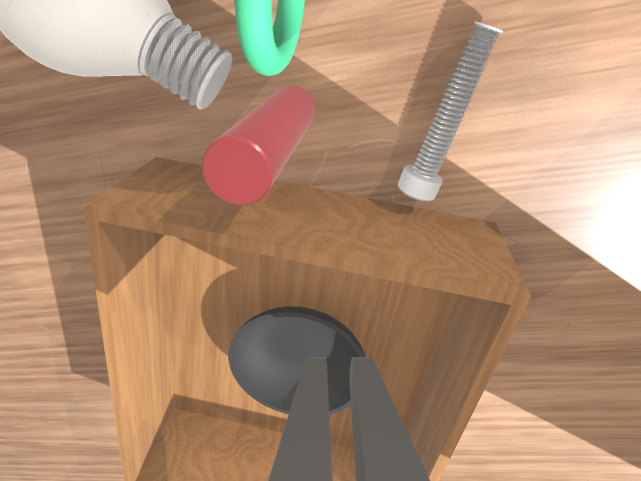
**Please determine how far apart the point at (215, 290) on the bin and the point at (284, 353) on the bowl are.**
approximately 5.9 cm

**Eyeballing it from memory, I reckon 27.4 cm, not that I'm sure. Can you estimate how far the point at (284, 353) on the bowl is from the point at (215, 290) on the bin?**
approximately 5.9 cm

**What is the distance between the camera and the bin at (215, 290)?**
approximately 25.5 cm

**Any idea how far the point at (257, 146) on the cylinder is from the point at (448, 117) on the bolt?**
approximately 9.4 cm

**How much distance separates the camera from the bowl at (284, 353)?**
approximately 26.7 cm

